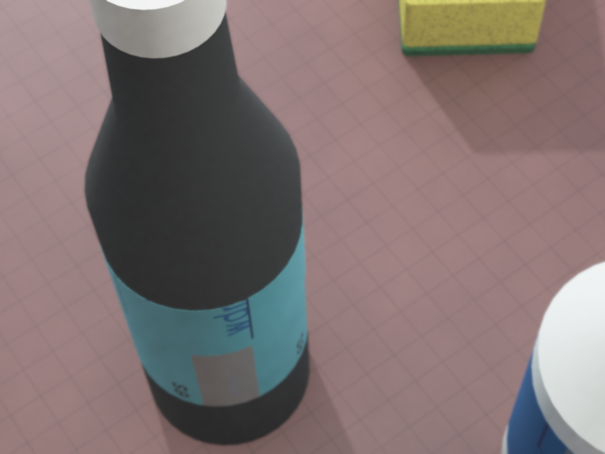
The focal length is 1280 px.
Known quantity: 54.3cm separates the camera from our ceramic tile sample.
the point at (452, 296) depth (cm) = 48.8
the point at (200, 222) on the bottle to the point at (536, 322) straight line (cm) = 19.5
